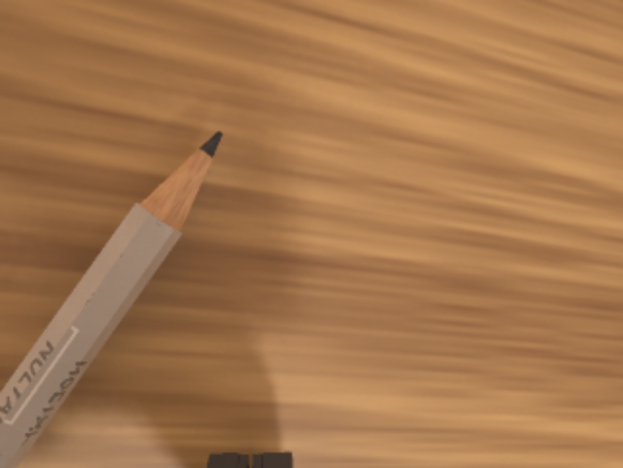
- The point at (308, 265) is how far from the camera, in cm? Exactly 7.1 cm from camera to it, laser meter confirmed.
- Depth: 7.1 cm.
